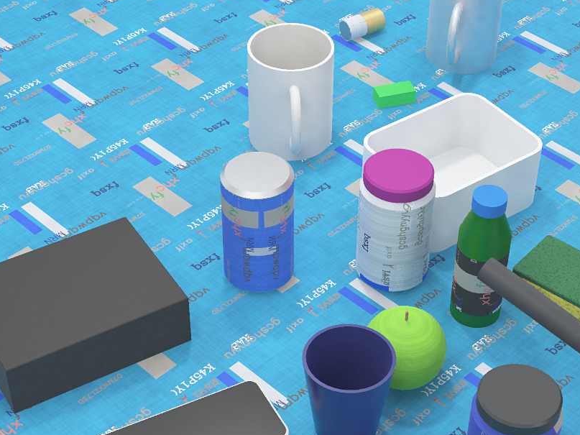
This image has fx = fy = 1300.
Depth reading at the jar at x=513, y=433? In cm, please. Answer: Somewhere near 97.5 centimetres.
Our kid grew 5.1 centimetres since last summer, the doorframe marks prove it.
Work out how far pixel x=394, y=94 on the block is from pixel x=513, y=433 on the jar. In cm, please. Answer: roughly 54.9 centimetres
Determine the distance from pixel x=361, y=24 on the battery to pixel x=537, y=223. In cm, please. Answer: 37 centimetres
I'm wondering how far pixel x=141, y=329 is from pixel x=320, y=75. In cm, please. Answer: Approximately 34.2 centimetres.
